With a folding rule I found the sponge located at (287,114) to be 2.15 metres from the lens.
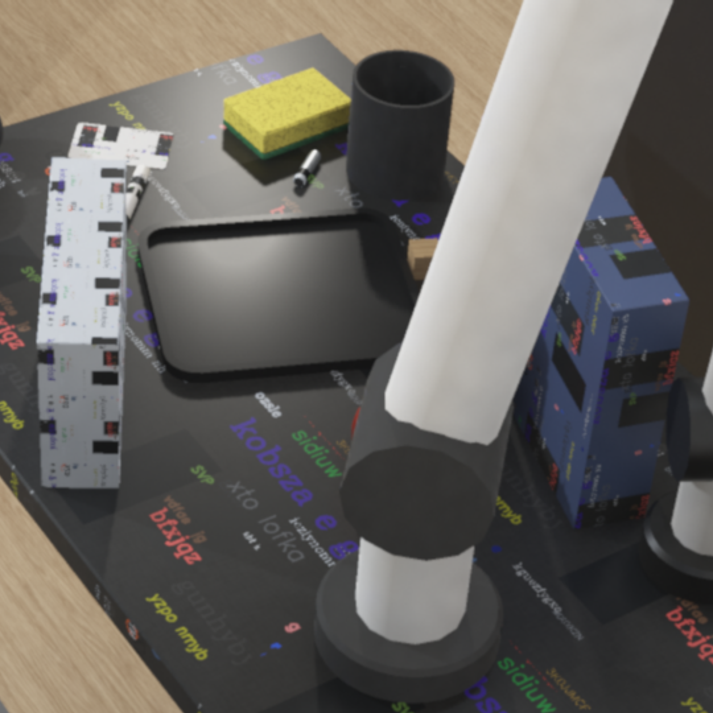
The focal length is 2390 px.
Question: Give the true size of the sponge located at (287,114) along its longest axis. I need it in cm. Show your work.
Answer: Distance = 215.0 cm (given)
Edge pixels: (233, 133), (342, 93)
Size in the image = √((342 − 233)² + (133 − 93)²) = 116 px
True size = distance × size in the image ÷ focal length = 215.0 × 116 ÷ 2390 = 10.4 cm
